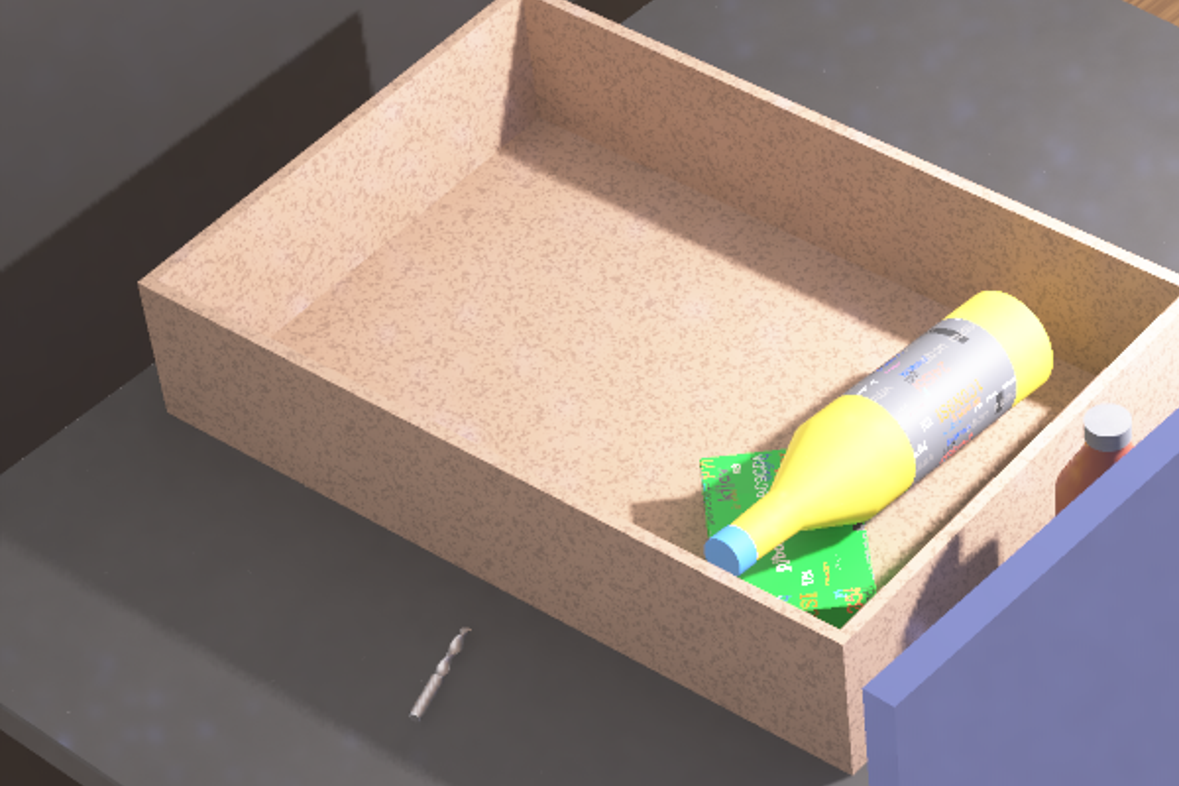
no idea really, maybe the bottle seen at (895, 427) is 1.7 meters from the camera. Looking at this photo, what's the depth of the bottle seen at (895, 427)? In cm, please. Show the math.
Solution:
True span ≈ 7.4 cm
Endpoints: (841, 398), (909, 489)
Apparent span = √((909 − 841)² + (489 − 398)²) = 114 px
Focal length ≈ 4200 px
Distance = focal length × true span / apparent span = 4200 × 7.4 / 114 = 272.6 cm
